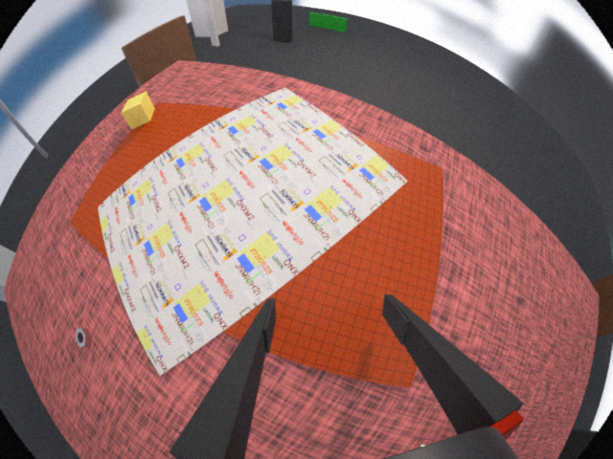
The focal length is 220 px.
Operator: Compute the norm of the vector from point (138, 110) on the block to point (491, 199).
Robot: about 0.494 m
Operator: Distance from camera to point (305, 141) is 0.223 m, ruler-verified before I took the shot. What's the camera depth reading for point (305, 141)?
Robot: 0.223 m
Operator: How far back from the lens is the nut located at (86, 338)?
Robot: about 0.123 m
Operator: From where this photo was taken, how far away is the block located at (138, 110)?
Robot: about 0.217 m
